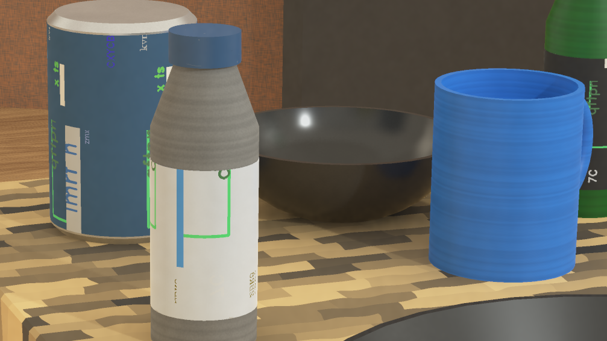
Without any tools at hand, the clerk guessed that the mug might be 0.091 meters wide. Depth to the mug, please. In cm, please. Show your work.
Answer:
True span ≈ 7.2 cm
Edge pixels: (431, 172), (584, 178)
Span in the image = √((584 - 431)² + (178 - 172)²) = 153 px
Focal length ≈ 2050 px
Depth = focal length · true span / span in the image = 2050 · 7.2 / 153 = 96.5 cm
